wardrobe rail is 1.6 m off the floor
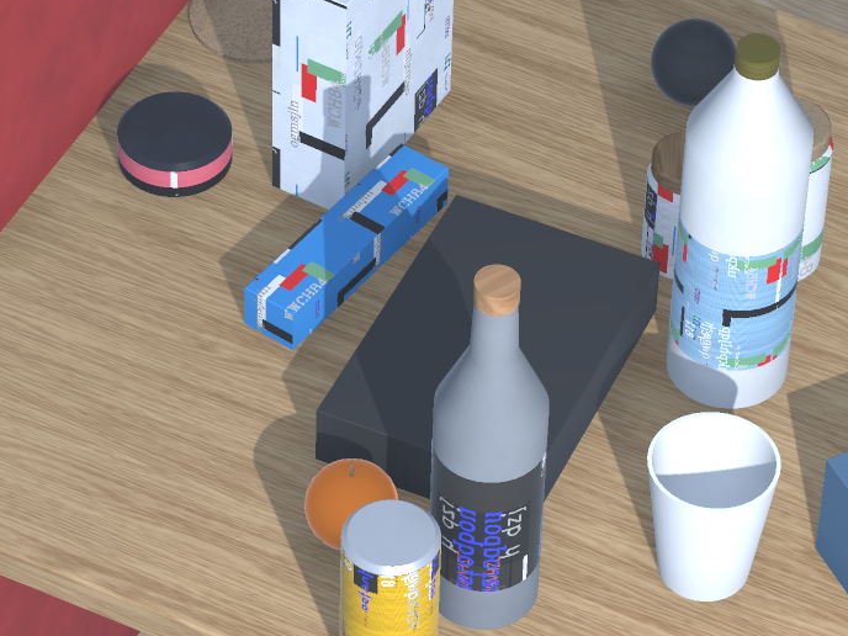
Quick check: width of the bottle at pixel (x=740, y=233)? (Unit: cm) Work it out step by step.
Distance ≈ 313.4 cm
Endpoints: (679, 215), (802, 226)
Span in pixels = √((802 − 679)² + (226 − 215)²) = 123 px
Focal length ≈ 4530 px
Physical span = distance × span in pixels / focal length = 313.4 × 123 / 4530 = 8.5 cm
